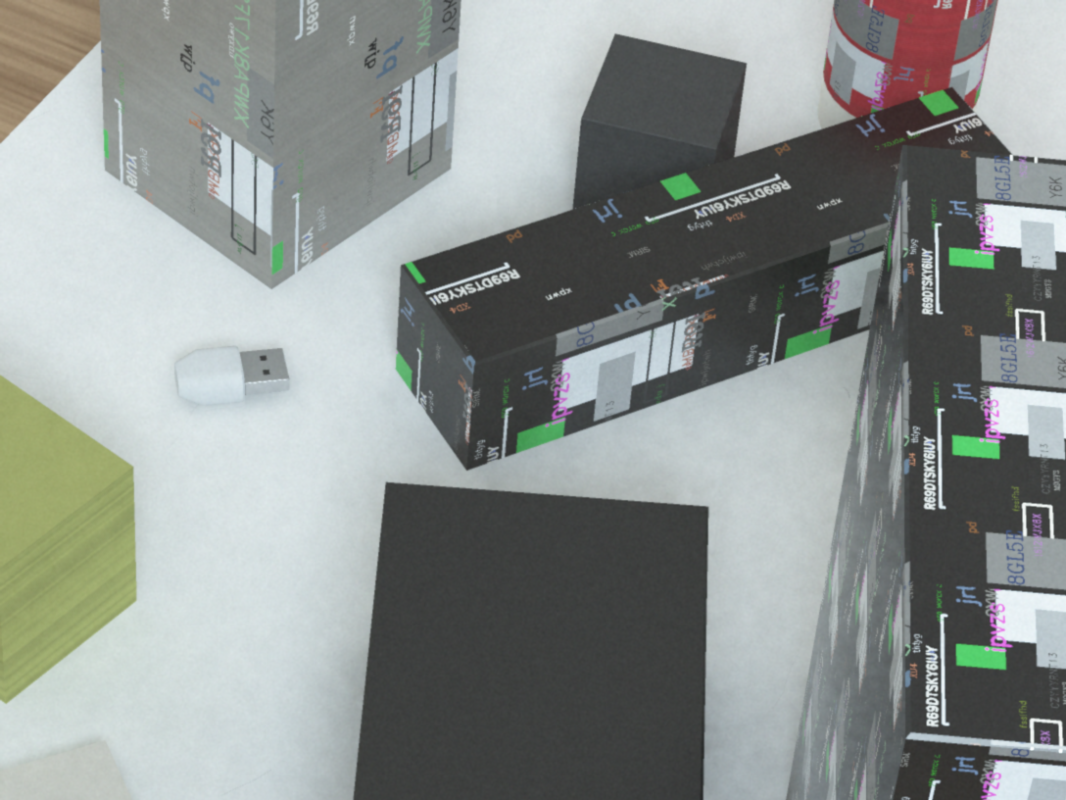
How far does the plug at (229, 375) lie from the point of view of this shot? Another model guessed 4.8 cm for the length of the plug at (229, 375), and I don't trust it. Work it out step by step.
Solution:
True span ≈ 2.9 cm
Endpoints: (176, 379), (286, 368)
Span in the image = √((286 - 176)² + (379 - 368)²) = 111 px
Focal length ≈ 3680 px
Distance from the camera = focal length × true span / span in the image = 3680 × 2.9 / 111 = 96.1 cm
